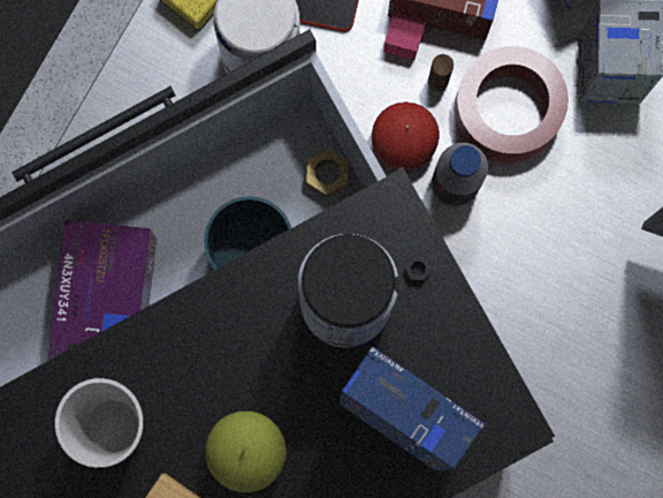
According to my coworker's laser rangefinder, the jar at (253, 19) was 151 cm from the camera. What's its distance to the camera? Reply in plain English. 151 cm.
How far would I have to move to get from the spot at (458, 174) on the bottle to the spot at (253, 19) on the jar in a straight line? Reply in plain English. Straight line: 26 cm.
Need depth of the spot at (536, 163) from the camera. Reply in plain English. It's 164 cm away.
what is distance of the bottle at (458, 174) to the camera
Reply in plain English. The depth is 152 cm.
